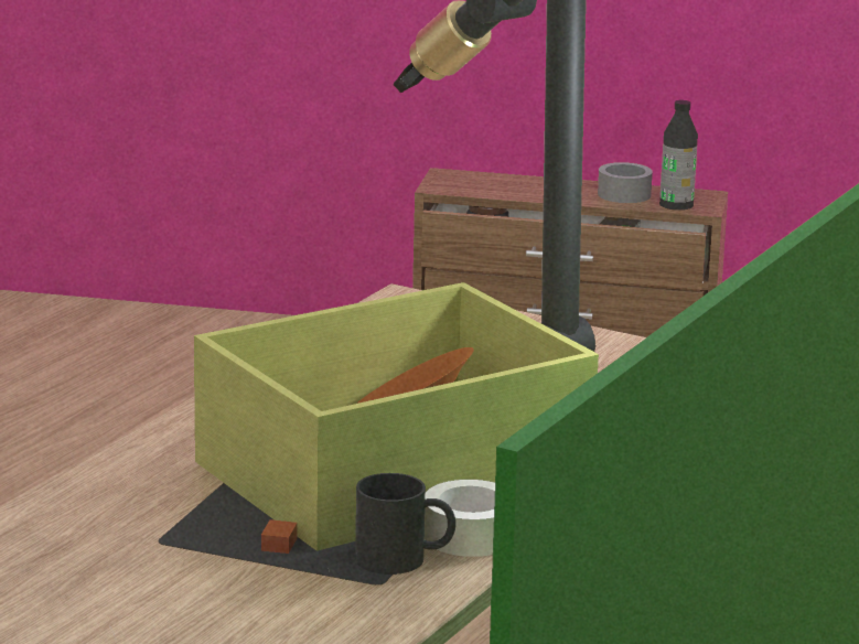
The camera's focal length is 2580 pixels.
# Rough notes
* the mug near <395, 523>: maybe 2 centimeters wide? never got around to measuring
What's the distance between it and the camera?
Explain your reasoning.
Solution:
True size ≈ 11.5 cm
Opposite edges: (356, 523), (455, 523)
Apparent size = 455 - 356 = 99 px
Depth = focal length * true size / apparent size = 2580 * 11.5 / 99 = 299.7 cm
